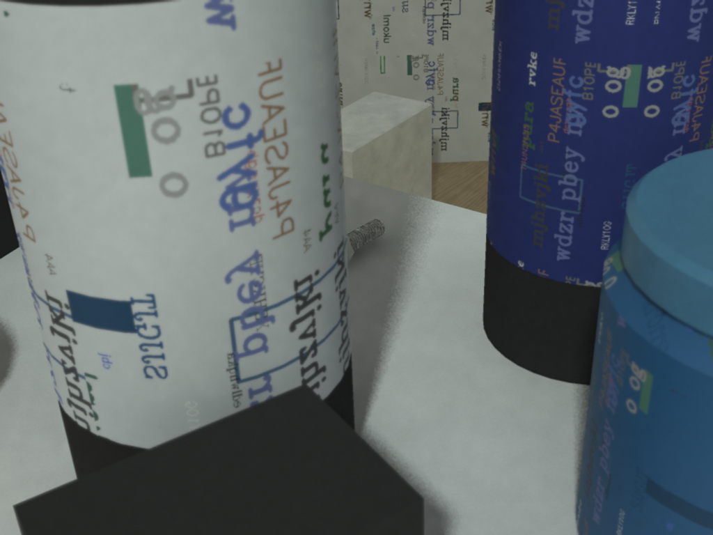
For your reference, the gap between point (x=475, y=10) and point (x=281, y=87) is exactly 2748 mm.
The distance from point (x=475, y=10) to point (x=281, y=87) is 2748 mm.
